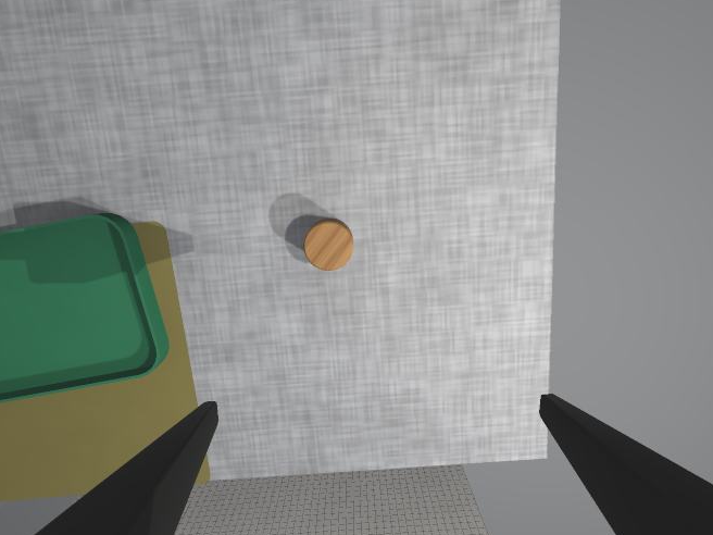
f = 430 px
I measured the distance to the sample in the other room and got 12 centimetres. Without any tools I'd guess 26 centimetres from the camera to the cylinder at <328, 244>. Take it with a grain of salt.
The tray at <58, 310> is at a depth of 40 centimetres.
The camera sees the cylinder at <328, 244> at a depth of 36 centimetres.
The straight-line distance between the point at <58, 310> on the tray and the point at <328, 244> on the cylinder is 27 centimetres.
